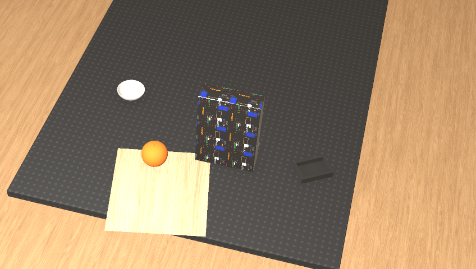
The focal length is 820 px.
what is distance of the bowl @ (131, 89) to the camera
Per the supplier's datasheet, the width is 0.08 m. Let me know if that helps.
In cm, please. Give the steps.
True span = 8.0 cm (from the question)
Edge pixels: (117, 90), (144, 90)
Span in the image = 144 - 117 = 27 px
Depth = focal length × true span / span in the image = 820 × 8.0 / 27 = 243.0 cm
